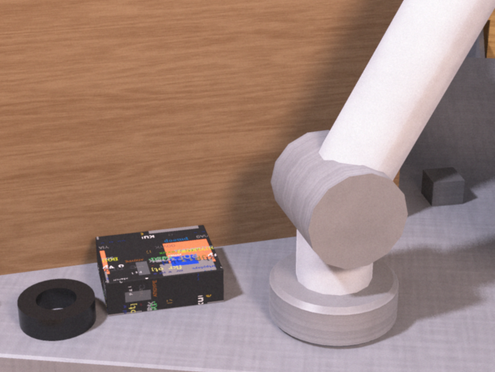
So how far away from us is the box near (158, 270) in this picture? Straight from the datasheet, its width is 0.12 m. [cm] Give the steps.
True span ≈ 12.0 cm (from the question)
Edges: (99, 276), (219, 261)
Apparent span = √((219 - 99)² + (276 - 261)²) = 121 px
Focal length ≈ 1030 px
Depth = focal length × true span / apparent span = 1030 × 12.0 / 121 = 102.1 cm
